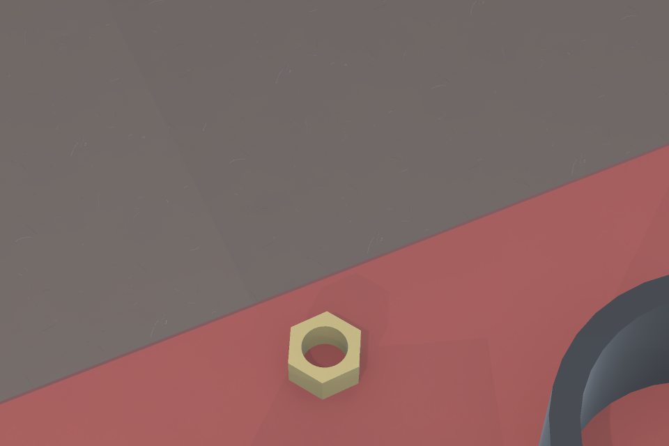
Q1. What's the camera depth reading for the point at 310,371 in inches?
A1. 18

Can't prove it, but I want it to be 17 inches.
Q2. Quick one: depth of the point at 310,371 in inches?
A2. 18

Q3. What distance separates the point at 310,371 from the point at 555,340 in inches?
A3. 3

